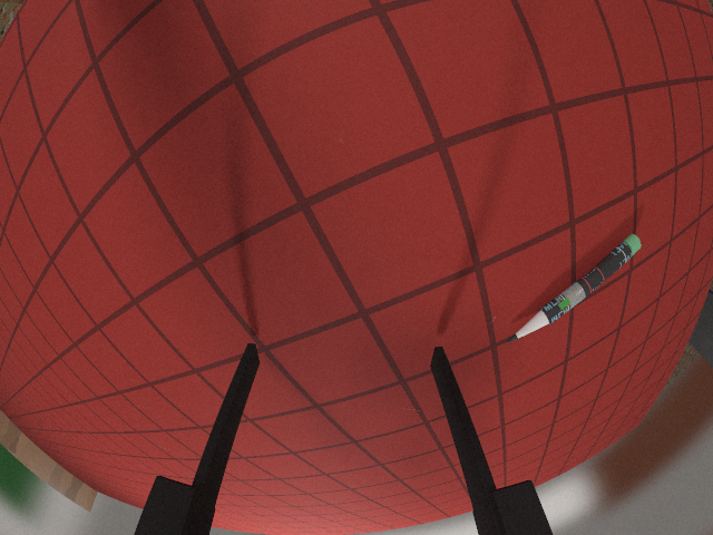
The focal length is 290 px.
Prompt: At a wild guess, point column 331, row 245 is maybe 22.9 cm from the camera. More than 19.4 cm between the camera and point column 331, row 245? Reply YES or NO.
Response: NO

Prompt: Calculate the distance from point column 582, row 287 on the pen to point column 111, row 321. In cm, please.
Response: 26.7

